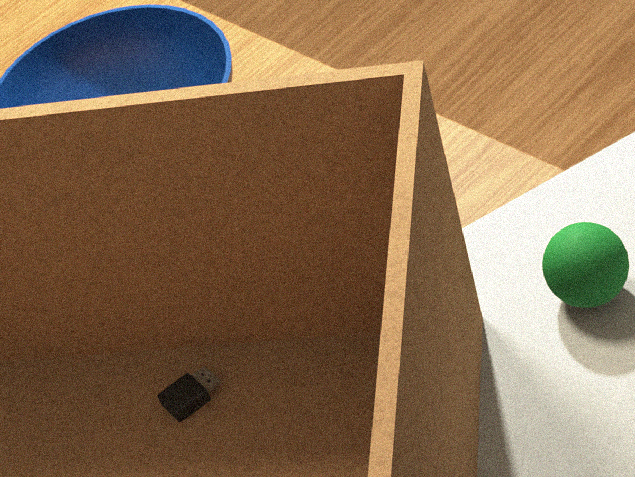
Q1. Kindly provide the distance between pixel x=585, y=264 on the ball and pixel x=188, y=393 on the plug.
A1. 208 mm

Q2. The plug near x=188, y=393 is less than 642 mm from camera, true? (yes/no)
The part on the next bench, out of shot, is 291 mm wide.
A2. no

